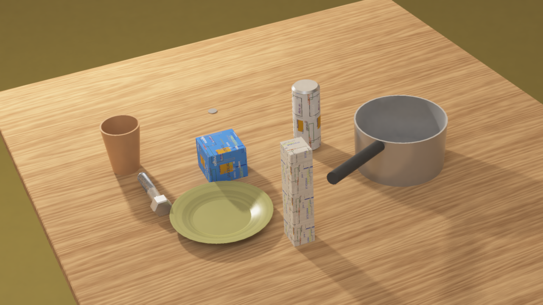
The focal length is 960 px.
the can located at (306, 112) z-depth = 1.79 m
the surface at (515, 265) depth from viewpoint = 1.54 m
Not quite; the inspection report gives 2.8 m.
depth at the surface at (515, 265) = 2.8 m
